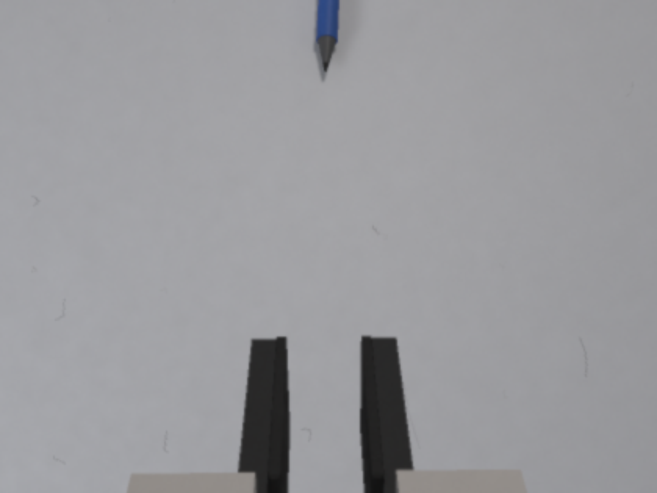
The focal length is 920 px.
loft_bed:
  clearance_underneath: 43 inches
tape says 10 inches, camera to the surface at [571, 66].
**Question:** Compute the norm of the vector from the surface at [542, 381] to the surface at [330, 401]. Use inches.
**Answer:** approx. 2 inches

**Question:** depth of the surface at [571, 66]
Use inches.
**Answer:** 10 inches

